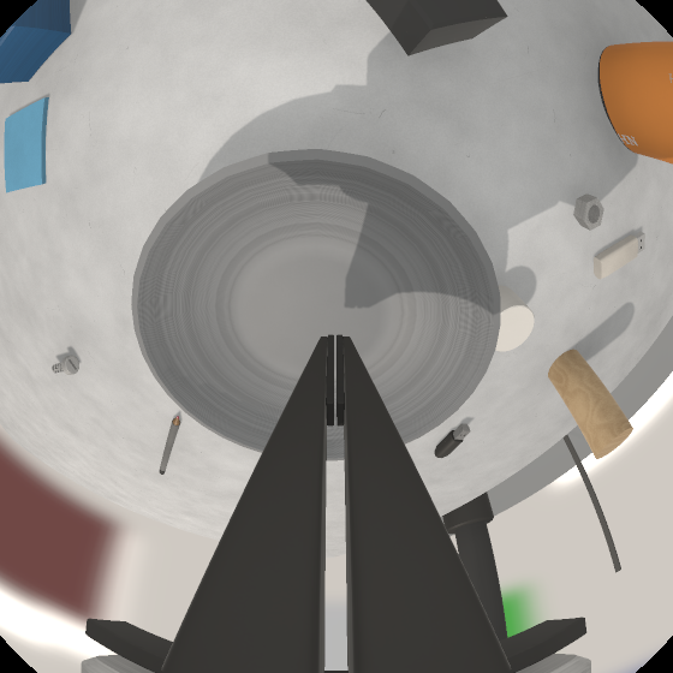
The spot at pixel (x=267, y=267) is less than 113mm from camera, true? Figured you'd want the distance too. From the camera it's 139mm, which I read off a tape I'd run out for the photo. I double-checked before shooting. No
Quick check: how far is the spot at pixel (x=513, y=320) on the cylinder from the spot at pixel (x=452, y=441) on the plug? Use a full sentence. Taking depth into account, the spot at pixel (x=513, y=320) on the cylinder and the spot at pixel (x=452, y=441) on the plug are 142mm apart.
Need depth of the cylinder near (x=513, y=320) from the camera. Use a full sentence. Measured from the camera, the cylinder near (x=513, y=320) is 136mm away.
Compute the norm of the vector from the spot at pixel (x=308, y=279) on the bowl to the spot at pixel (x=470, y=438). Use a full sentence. A string stretched from the spot at pixel (x=308, y=279) on the bowl to the spot at pixel (x=470, y=438) would measure 229mm.
